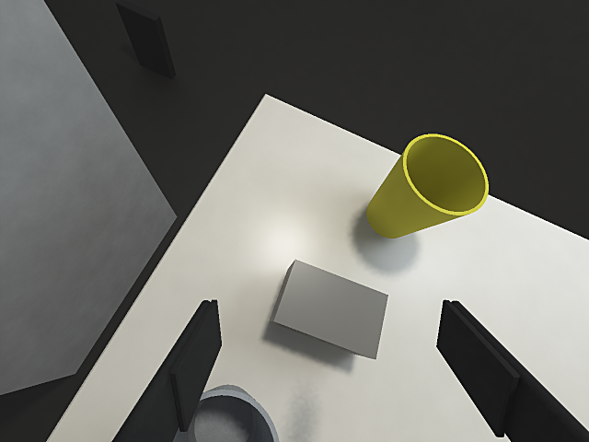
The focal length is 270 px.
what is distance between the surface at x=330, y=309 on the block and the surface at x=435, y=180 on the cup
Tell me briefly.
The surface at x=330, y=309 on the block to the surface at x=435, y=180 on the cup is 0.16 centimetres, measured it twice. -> It looks closer to 17.4 centimetres, so I'd double-check that 0.16 centimetres.
